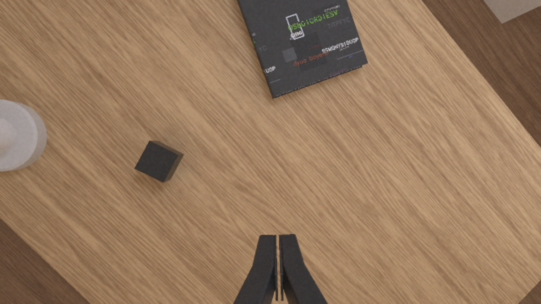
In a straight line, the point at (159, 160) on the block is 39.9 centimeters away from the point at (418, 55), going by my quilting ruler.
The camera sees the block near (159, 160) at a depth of 35.3 centimeters.
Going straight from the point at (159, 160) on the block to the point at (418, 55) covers 39.9 centimeters.
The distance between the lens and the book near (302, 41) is 38.7 centimeters.
